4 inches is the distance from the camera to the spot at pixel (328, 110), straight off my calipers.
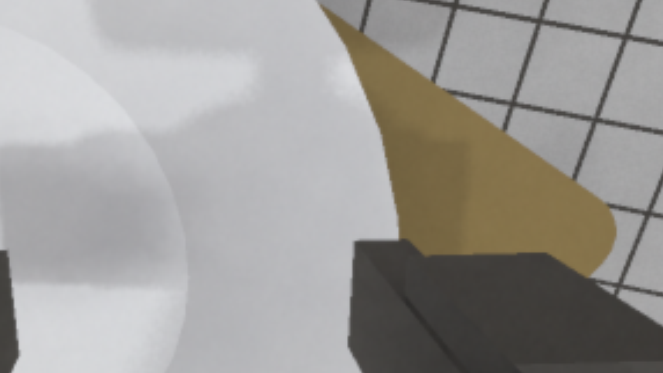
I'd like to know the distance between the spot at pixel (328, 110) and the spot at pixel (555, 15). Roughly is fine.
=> 2 inches.
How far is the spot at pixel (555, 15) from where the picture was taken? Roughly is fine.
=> 5 inches.
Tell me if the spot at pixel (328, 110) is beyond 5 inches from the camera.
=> No.
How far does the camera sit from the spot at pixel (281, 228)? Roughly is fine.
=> 4 inches.
